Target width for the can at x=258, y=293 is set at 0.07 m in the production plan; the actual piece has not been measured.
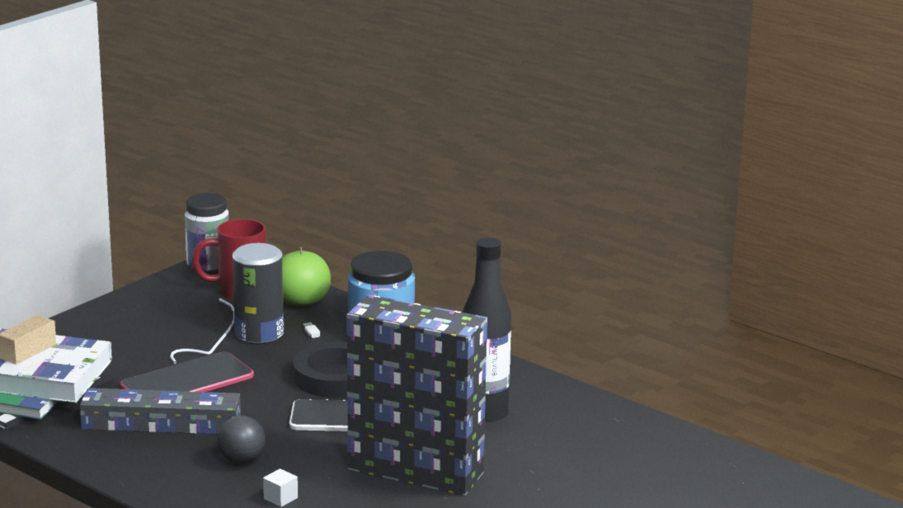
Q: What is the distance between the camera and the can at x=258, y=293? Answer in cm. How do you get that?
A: Real size ≈ 6.4 cm
Edges: (234, 294), (282, 293)
Size in pixels = √((282 - 234)² + (294 - 293)²) = 48 px
Focal length ≈ 2130 px
Distance from the camera = focal length · real size / size in pixels = 2130 · 6.4 / 48 = 284.0 cm
